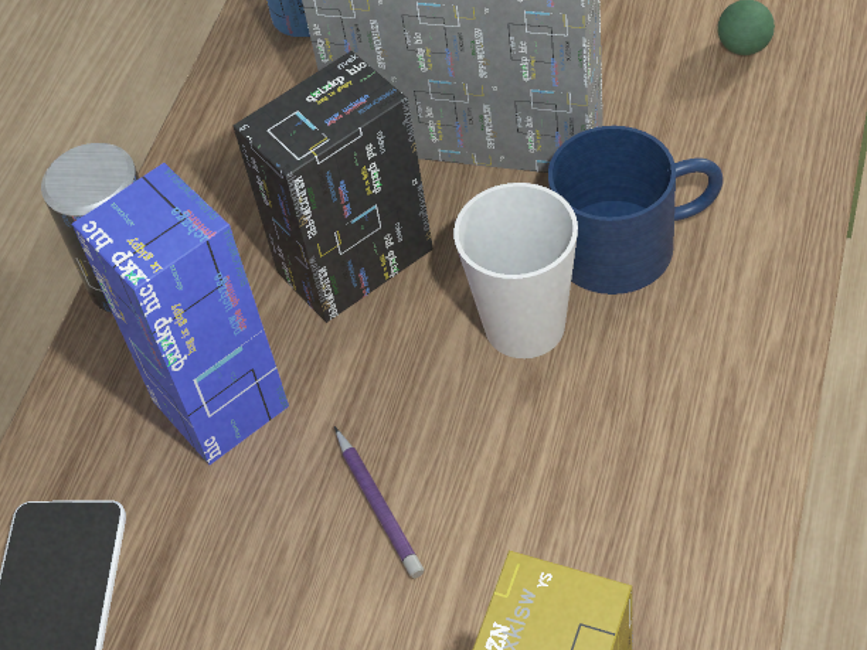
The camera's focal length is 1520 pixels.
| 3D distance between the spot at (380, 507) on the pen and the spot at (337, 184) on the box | 0.212 m |
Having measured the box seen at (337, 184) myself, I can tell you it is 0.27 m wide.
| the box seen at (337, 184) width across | 0.27 m |
